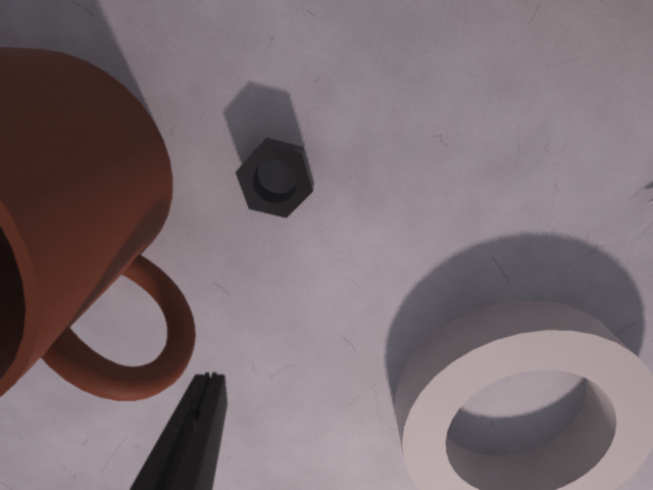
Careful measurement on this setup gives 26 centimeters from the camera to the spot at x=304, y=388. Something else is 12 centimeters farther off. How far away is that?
It works out to 38 centimeters.
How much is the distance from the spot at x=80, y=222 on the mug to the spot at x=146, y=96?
The direct distance between the spot at x=80, y=222 on the mug and the spot at x=146, y=96 works out to 8.9 centimeters.
